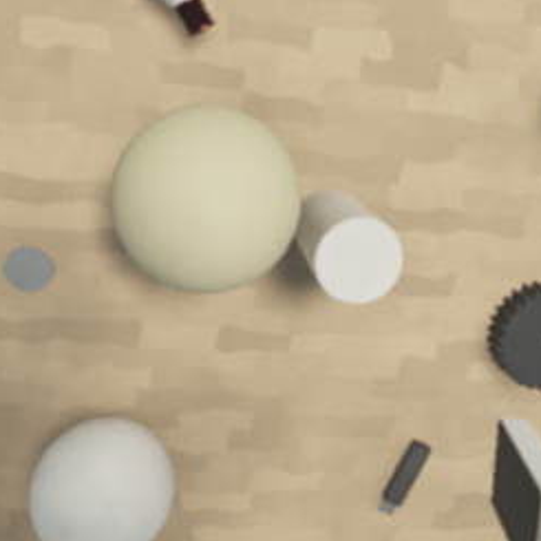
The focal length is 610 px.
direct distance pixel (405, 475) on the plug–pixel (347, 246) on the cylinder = 14.1 centimetres
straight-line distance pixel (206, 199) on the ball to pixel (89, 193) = 8.2 centimetres
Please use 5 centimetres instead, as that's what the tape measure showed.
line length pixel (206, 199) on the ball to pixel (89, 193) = 5 centimetres
